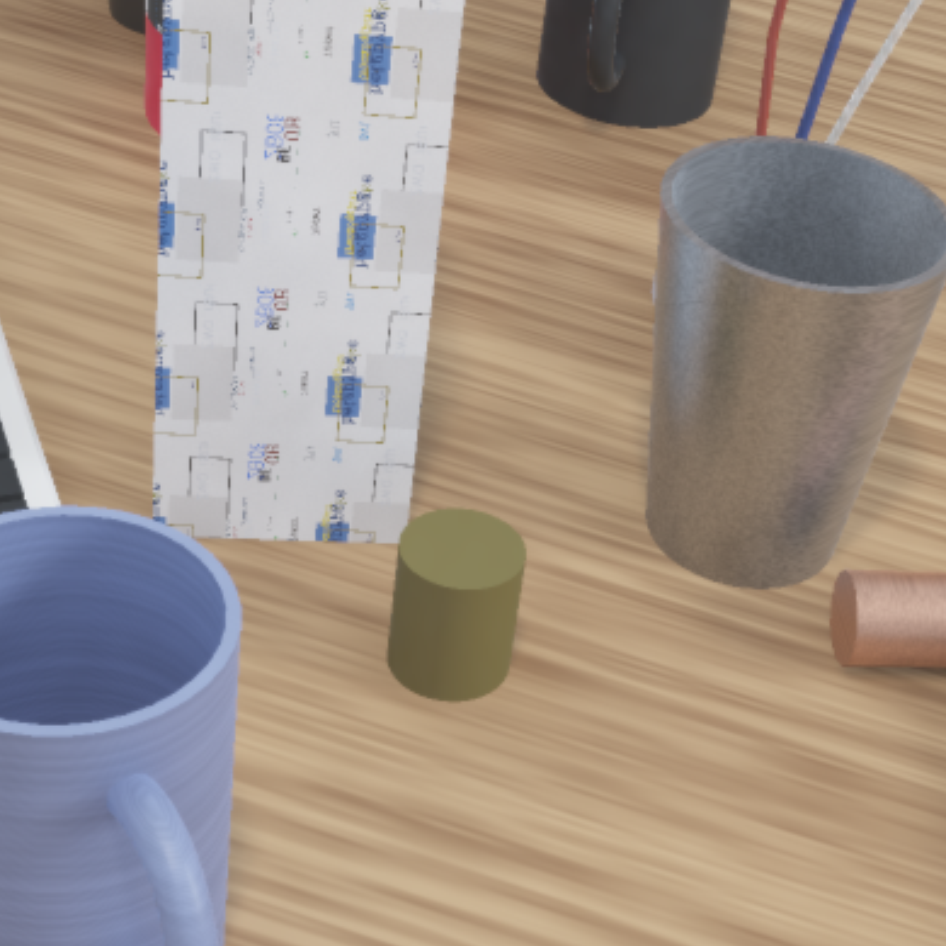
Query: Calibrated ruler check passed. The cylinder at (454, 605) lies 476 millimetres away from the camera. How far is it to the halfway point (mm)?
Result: 238 millimetres
